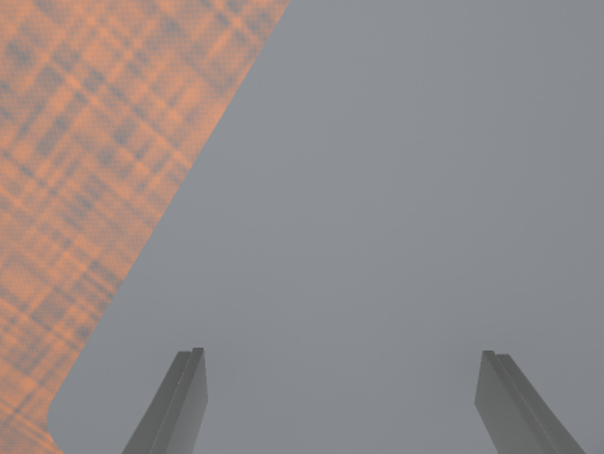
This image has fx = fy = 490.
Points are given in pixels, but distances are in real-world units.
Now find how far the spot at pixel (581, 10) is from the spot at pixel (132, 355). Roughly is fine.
11 cm
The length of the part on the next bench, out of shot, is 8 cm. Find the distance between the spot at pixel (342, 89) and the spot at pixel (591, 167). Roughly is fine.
5 cm
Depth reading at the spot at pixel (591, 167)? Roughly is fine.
9 cm
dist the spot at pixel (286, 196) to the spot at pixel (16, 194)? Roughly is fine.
5 cm
